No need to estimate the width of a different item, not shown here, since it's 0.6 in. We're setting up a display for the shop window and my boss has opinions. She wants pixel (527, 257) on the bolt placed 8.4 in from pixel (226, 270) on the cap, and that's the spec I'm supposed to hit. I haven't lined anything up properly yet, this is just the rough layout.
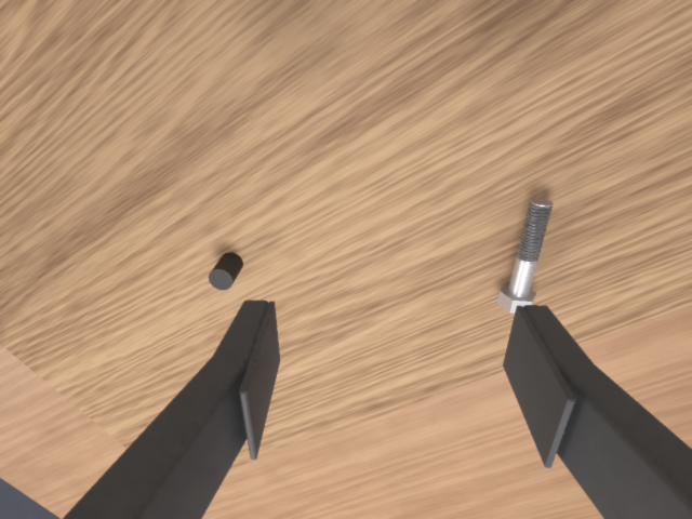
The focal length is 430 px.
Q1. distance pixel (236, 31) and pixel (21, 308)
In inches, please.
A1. 10.1 in.

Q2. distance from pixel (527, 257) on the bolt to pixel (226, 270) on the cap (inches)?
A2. 6.8 in.

